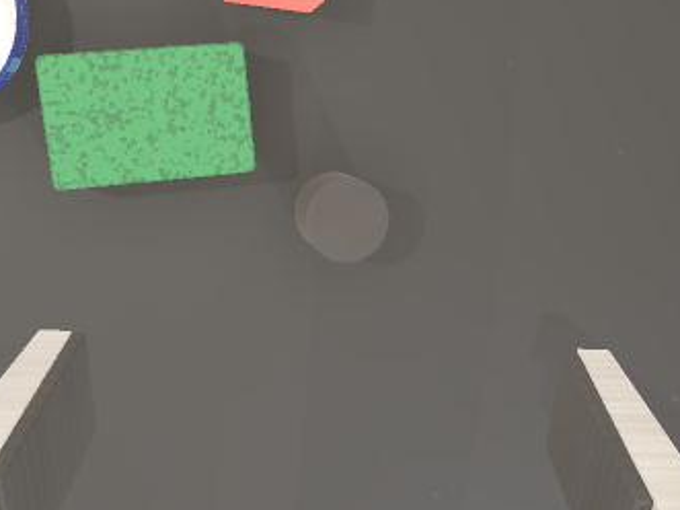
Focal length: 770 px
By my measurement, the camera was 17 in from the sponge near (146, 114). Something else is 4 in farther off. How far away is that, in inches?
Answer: 21 in
